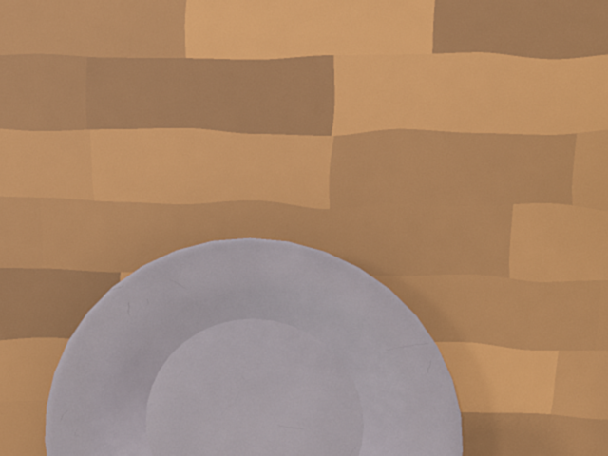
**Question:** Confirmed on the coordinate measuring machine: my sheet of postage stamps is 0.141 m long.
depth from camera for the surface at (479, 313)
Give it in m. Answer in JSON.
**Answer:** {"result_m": 0.231}

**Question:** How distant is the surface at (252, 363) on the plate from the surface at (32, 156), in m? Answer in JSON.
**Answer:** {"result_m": 0.122}

